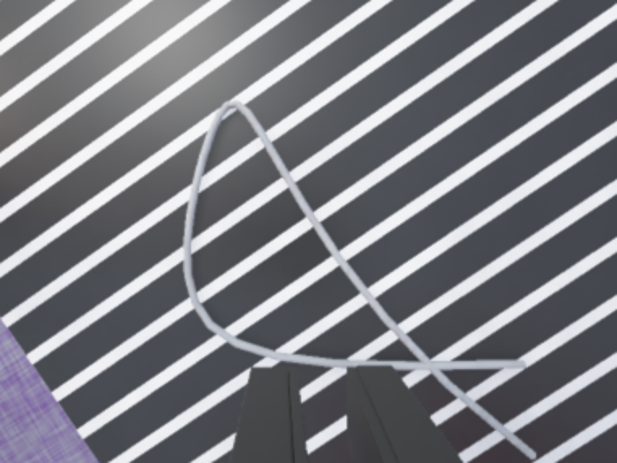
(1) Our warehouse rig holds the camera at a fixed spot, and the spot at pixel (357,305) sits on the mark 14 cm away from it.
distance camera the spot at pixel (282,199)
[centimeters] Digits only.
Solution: 13.6
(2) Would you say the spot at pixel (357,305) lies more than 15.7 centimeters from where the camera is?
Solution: Nope
